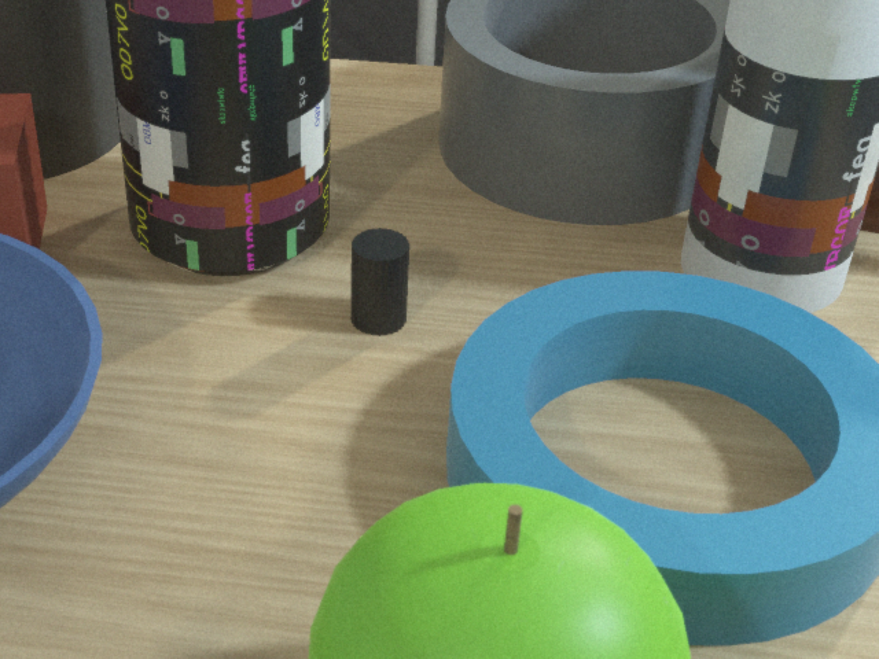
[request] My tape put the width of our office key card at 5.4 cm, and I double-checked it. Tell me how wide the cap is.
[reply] ~1.6 cm
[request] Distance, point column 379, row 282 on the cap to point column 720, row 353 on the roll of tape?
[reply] ~9.5 cm
